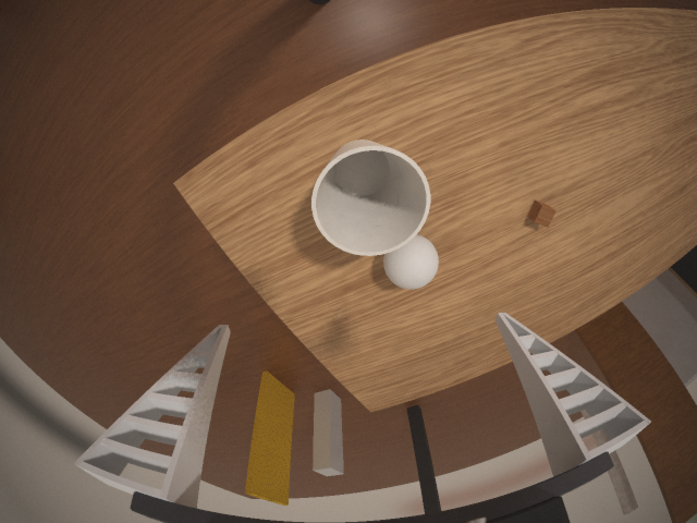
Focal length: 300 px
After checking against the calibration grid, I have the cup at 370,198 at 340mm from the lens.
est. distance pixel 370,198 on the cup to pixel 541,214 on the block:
242mm
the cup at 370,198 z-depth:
340mm
